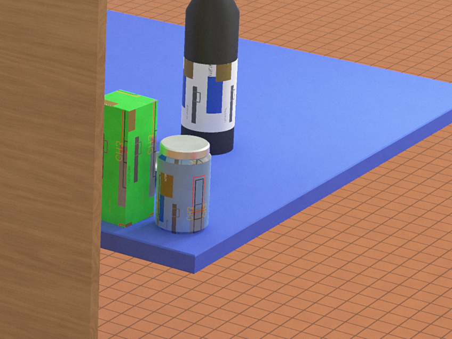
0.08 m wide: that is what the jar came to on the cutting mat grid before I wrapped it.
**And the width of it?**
0.08 m

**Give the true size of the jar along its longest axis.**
~0.15 m

